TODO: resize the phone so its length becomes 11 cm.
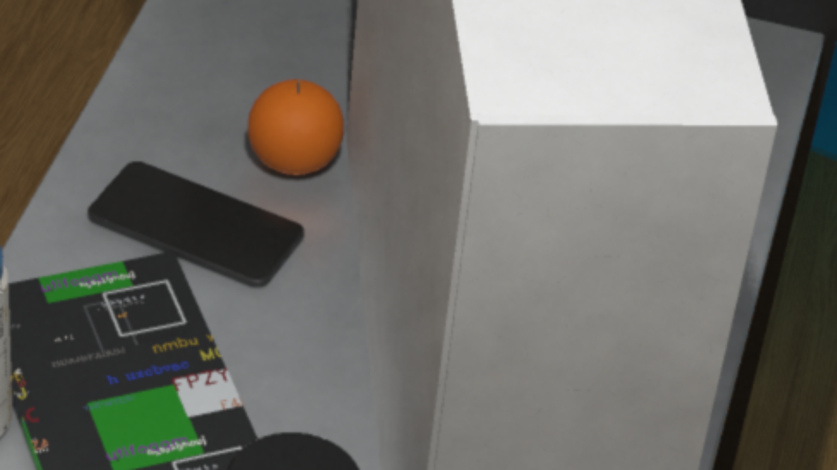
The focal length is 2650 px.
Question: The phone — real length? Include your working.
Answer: Distance from the camera ~ 193.6 cm
Edges: (105, 187), (287, 259)
Apparent size = sqrt((287 - 105)**2 + (259 - 187)**2) = 196 px
True size = distance from the camera * apparent size / focal length = 193.6 * 196 / 2650 = 14.3 cm
